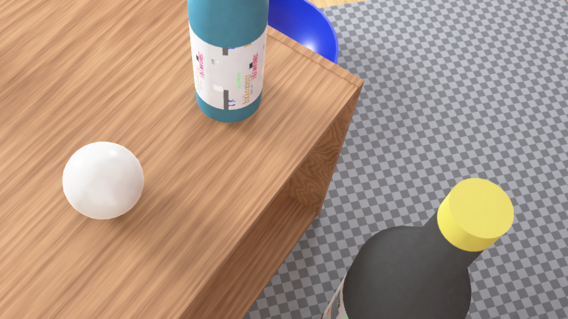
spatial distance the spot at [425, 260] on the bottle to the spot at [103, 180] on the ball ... 17 centimetres
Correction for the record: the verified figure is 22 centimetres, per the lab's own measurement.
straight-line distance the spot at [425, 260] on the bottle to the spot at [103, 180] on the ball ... 22 centimetres
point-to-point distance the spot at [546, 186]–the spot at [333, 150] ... 37 centimetres
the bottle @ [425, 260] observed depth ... 38 centimetres
